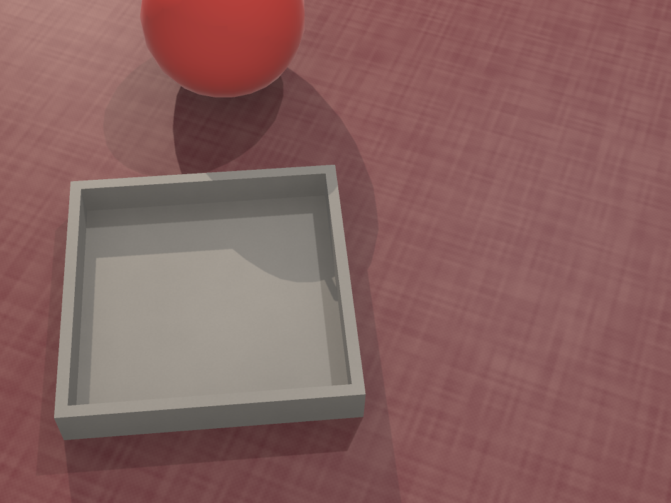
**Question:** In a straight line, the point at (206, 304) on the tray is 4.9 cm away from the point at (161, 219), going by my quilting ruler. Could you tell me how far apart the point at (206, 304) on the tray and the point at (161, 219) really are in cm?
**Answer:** 4.9 cm

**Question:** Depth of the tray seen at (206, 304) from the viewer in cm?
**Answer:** ~40.7 cm

